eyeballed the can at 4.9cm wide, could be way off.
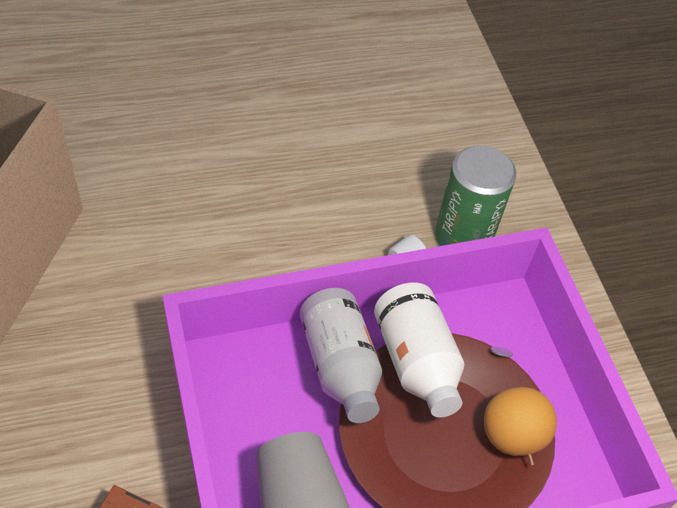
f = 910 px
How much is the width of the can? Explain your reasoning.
Depth: about 94.1 cm
Endpoints: (445, 191), (505, 207)
Span in the image = sqrt((505 - 445)^2 + (207 - 191)^2) = 62 px
True span = depth * span in the image / focal length = 94.1 * 62 / 910 = 6.4 cm
